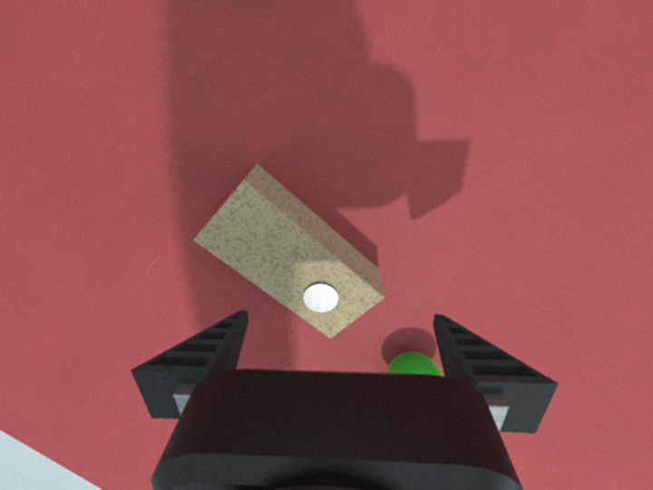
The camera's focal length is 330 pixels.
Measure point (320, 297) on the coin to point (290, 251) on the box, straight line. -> Straight line: 3.4 centimeters.
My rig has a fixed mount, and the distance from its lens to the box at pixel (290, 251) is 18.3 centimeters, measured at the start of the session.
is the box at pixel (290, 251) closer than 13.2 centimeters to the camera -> no
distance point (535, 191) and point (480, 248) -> Straight line: 4.6 centimeters.
